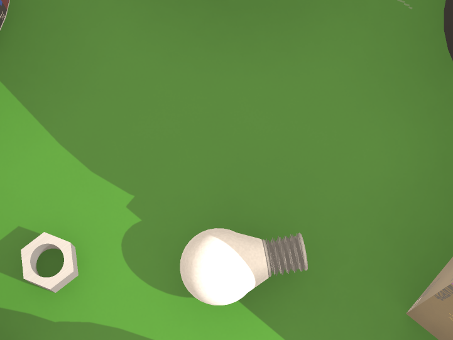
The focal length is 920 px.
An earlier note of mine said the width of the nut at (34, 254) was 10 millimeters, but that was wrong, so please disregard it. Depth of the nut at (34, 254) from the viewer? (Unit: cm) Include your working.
Real size: about 2.0 cm
Edges: (20, 250), (78, 274)
Apparent size = sqrt((78 - 20)^2 + (274 - 250)^2) = 63 px
Distance = focal length * real size / apparent size = 920 * 2.0 / 63 = 29.2 cm
